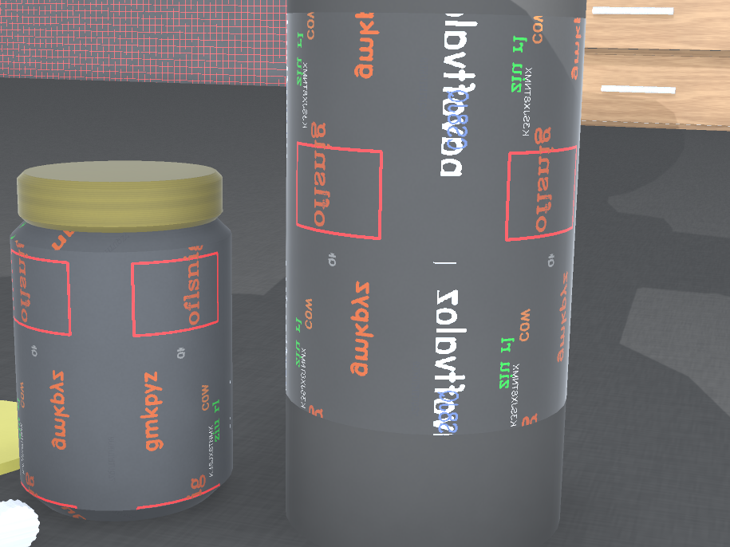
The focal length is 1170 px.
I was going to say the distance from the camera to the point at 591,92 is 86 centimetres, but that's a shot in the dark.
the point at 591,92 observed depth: 208 centimetres
